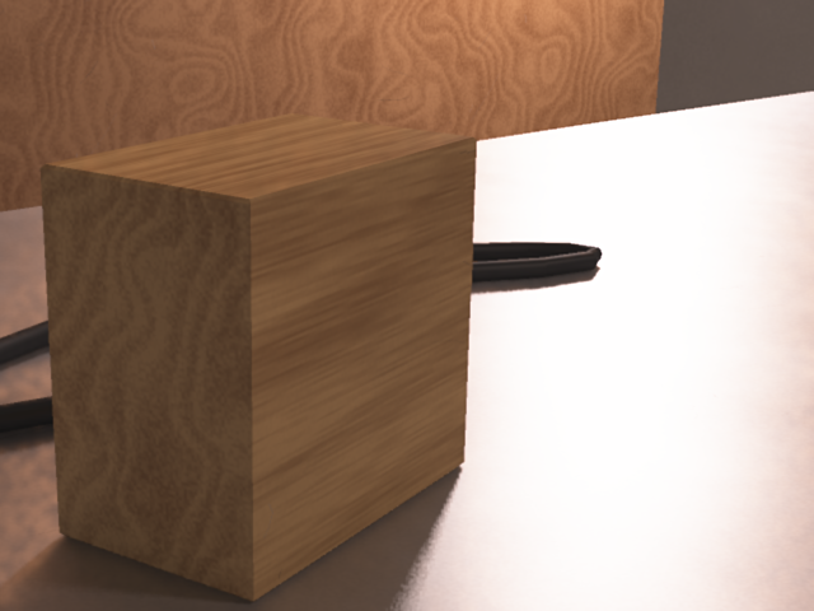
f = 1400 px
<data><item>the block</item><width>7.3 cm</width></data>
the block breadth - 7.3 cm
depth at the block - 19.4 cm
